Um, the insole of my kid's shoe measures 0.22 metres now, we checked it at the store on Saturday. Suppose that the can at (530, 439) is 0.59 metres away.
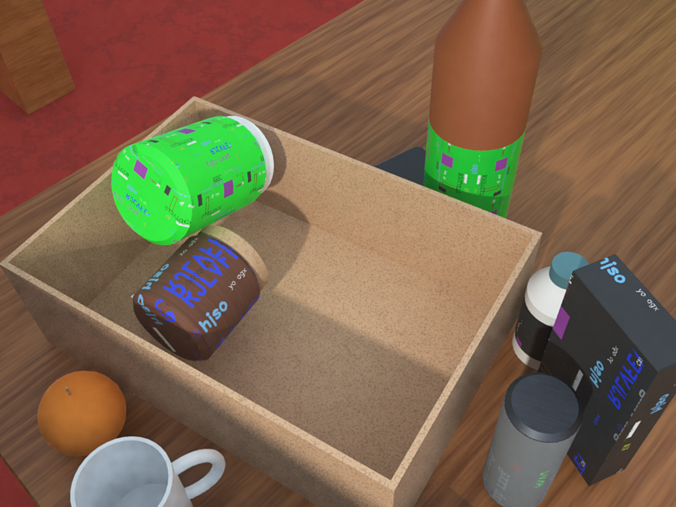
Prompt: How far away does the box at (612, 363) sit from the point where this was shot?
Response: 0.61 metres

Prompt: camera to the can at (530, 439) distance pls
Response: 0.59 metres

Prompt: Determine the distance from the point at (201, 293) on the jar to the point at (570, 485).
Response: 0.42 metres

